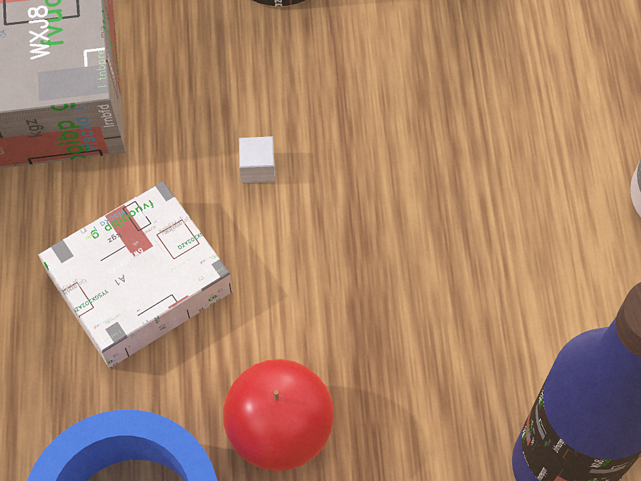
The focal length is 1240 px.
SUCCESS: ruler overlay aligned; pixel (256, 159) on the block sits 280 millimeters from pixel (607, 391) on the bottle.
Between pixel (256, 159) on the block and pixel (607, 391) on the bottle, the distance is 280 millimeters.
